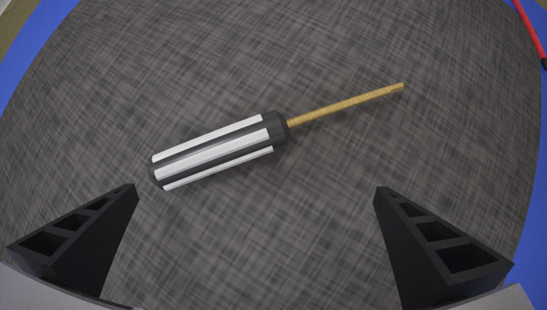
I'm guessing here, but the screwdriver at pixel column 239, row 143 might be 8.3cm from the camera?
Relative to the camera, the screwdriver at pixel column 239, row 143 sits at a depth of 11cm.
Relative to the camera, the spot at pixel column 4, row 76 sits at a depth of 16cm.
